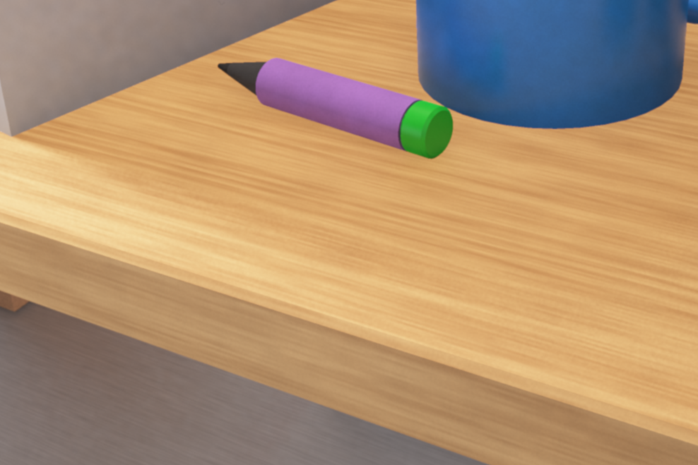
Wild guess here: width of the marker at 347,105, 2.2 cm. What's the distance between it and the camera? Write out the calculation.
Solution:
Real size ≈ 1.6 cm
Endpoints: (326, 125), (342, 77)
Size in pixels = √((342 - 326)² + (125 - 77)²) = 51 px
Focal length ≈ 1220 px
Distance = focal length × real size / size in pixels = 1220 × 1.6 / 51 = 38.3 cm
